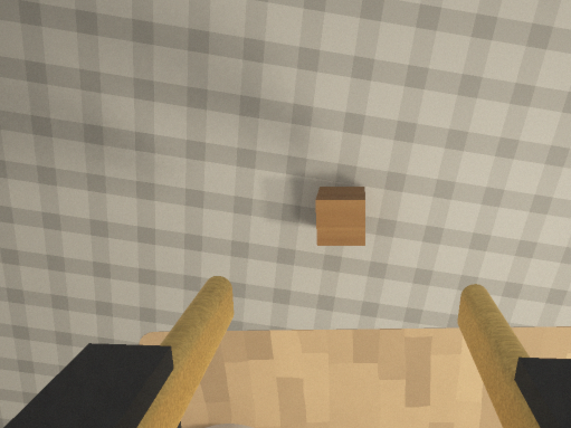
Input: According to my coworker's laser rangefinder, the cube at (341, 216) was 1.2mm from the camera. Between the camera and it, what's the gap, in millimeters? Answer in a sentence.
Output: Roughly 228mm. The 1.2mm figure must have the wrong number or unit.
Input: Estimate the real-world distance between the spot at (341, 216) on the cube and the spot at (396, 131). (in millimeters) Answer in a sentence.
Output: I get 60mm.
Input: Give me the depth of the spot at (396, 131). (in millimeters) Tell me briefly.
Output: Approximately 234mm.
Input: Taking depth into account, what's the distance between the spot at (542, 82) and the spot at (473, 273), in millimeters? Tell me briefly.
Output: Looks like 122mm.
